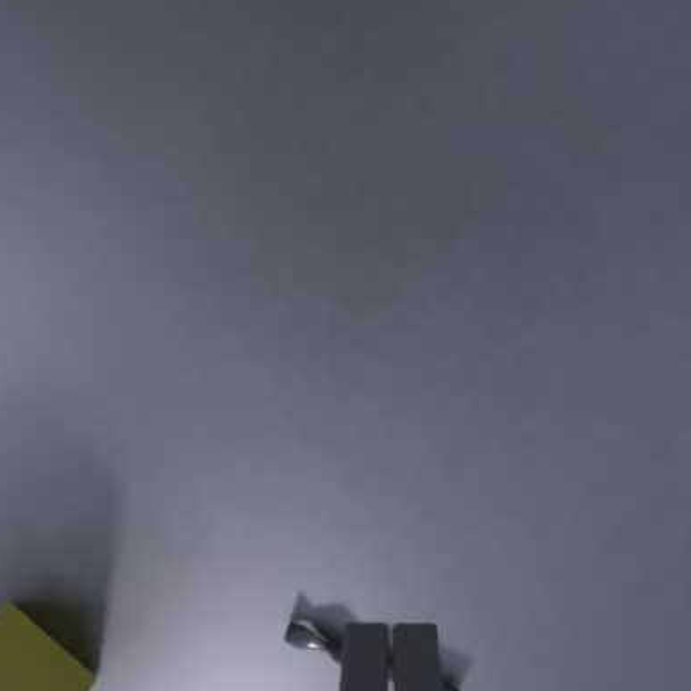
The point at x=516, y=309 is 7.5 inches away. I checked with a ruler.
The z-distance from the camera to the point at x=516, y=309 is 7.5 inches.
